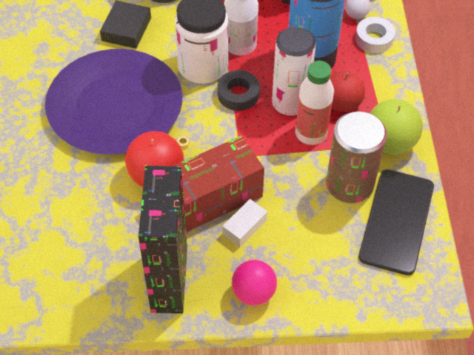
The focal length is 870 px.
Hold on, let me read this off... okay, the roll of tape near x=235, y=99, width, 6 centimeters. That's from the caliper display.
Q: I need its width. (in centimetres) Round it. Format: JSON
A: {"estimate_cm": 6}
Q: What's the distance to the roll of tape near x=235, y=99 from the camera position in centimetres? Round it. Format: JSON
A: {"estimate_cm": 125}
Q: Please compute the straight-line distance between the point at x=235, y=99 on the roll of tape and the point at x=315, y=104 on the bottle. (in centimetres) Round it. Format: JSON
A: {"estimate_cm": 14}
